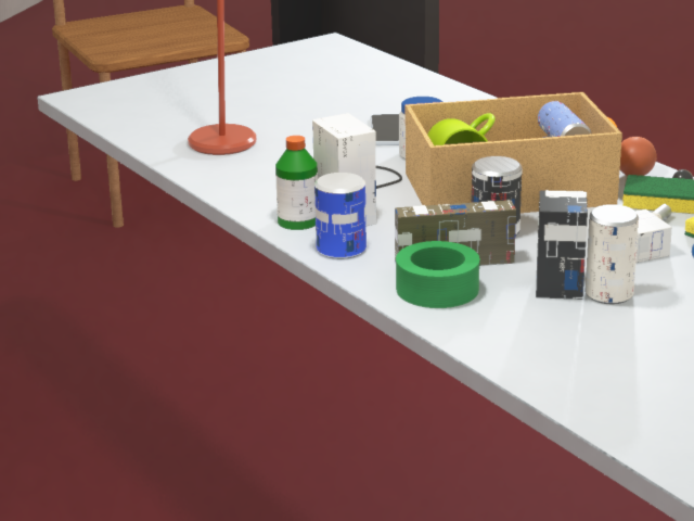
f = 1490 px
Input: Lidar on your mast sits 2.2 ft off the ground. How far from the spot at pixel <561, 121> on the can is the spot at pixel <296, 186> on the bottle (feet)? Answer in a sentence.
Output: The 3D distance between the spot at pixel <296, 186> on the bottle and the spot at pixel <561, 121> on the can comes to 1.4 ft.
